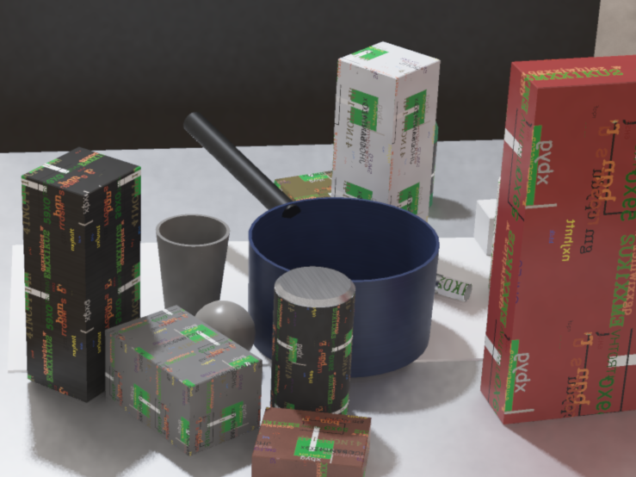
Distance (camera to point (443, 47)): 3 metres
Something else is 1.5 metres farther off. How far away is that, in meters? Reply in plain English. Going by the figure you gave, it's 4.5 metres.
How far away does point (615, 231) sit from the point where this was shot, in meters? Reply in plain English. The depth of point (615, 231) is 2.08 metres.
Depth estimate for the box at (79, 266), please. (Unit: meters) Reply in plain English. The distance from the camera to the box at (79, 266) is 2.08 metres.
